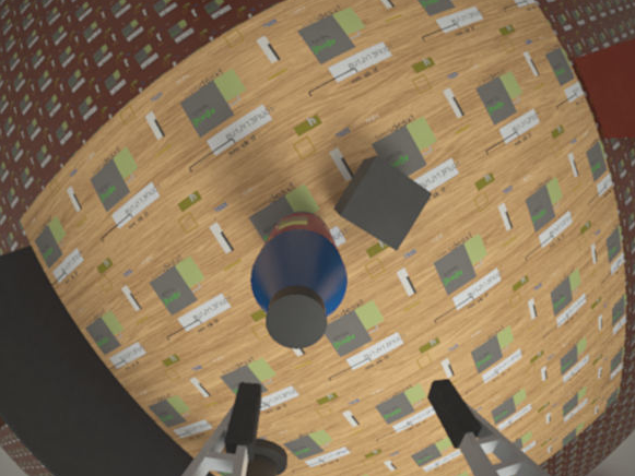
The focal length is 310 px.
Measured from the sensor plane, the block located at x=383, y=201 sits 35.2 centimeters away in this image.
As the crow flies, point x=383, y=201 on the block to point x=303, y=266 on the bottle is 16.5 centimeters.
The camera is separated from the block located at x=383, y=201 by 35.2 centimeters.
